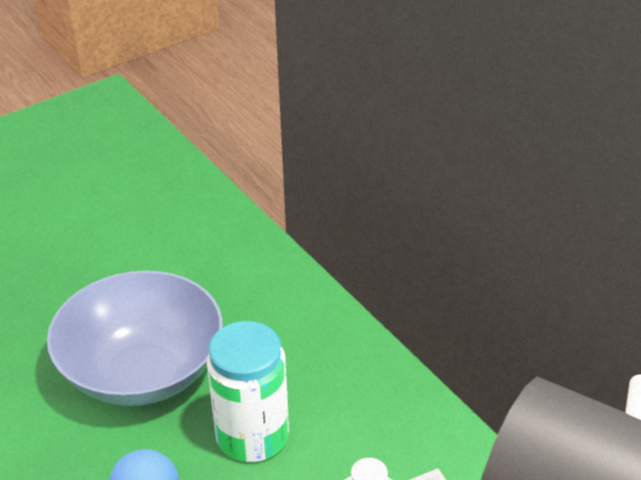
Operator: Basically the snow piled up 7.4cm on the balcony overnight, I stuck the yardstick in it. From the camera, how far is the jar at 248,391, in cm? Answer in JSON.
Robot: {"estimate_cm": 109.3}
